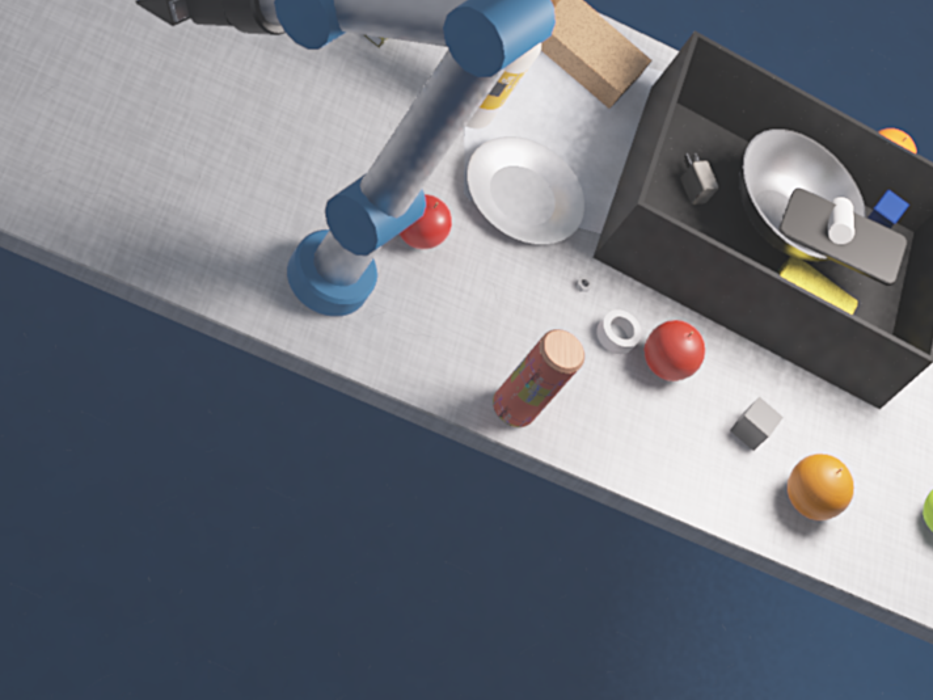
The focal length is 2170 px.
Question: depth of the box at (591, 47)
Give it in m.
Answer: It's roughly 2.69 metres from the lens.

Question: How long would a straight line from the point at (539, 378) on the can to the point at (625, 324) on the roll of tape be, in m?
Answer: 0.24 metres

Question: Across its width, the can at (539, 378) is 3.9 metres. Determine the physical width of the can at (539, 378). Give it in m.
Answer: I think there's been a mix-up: it looks like 0.05 metres, not 3.9 metres.

